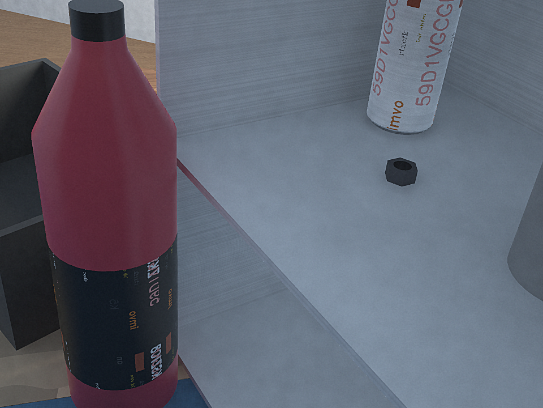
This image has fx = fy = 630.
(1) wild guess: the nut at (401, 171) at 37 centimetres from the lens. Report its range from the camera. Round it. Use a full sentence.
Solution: The depth of the nut at (401, 171) is 42 centimetres.
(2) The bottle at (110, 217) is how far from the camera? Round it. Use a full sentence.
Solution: The distance from the camera to the bottle at (110, 217) is 38 centimetres.
